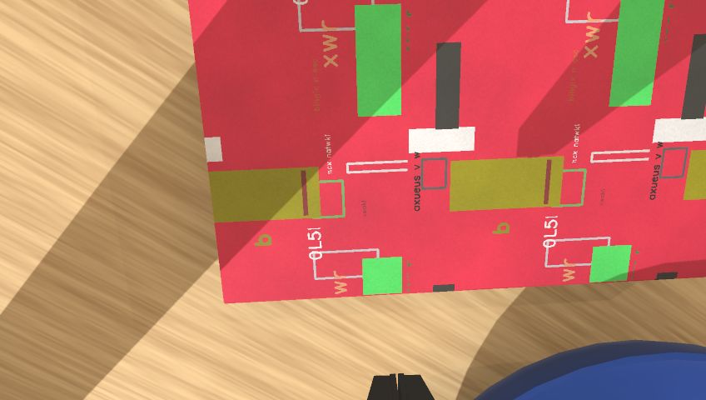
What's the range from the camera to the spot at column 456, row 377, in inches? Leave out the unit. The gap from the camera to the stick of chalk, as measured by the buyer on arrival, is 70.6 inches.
9.3
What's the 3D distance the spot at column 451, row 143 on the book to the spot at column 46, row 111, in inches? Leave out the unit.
6.2
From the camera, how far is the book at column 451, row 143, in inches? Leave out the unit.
7
